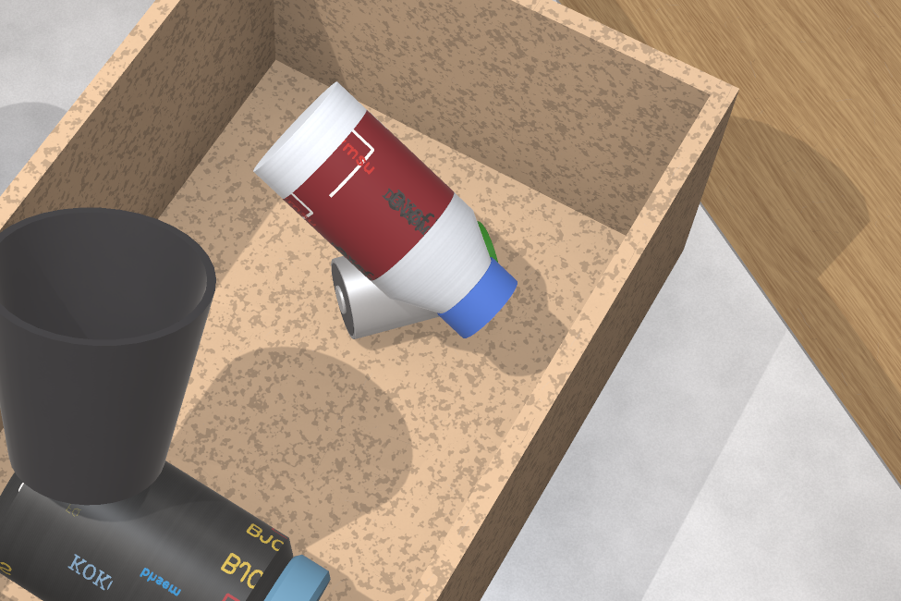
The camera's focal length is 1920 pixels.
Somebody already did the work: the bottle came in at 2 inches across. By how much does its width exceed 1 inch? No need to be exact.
1 inch
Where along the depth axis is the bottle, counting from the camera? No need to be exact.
approximately 31 inches
